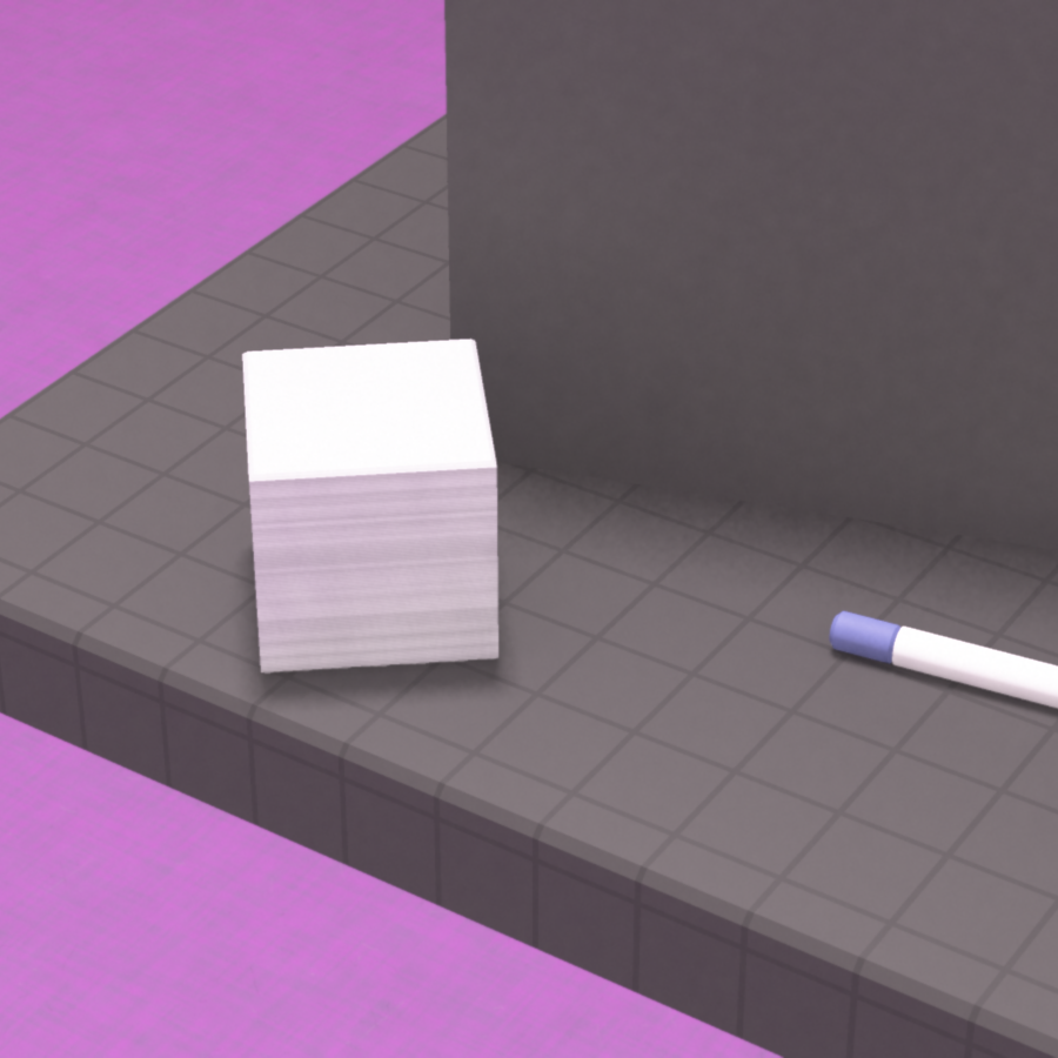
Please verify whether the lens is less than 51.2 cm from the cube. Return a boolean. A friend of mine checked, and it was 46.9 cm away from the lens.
true
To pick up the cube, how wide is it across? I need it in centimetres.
3.7 cm wide.
